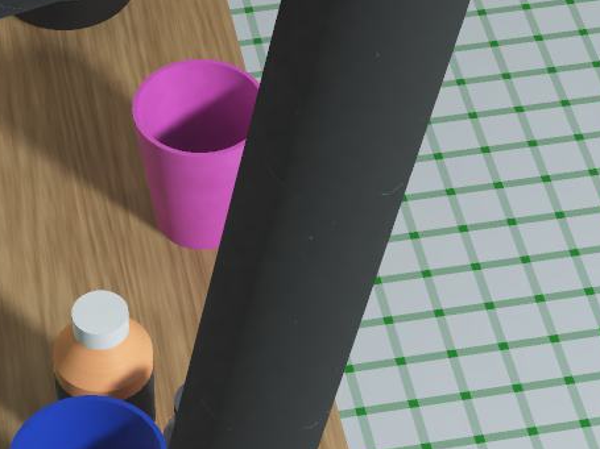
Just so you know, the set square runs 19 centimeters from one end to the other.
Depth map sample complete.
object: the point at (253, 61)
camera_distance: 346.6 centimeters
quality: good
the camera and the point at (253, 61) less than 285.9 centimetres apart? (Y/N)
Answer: N
